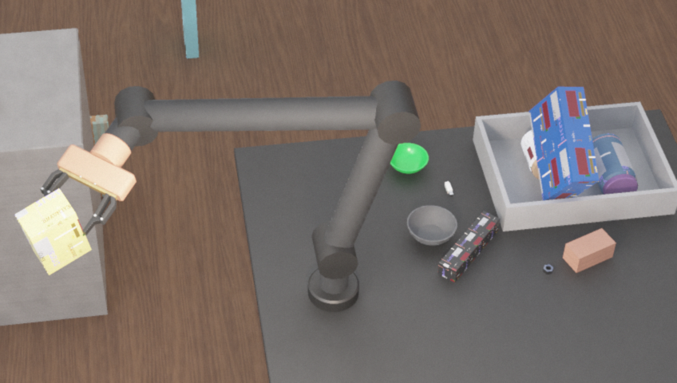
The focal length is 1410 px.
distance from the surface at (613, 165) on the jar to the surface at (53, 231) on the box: 1.3 meters
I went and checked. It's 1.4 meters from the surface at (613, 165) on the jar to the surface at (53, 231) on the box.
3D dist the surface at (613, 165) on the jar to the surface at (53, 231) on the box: 1.4 meters
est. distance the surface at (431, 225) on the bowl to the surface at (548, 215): 0.3 meters
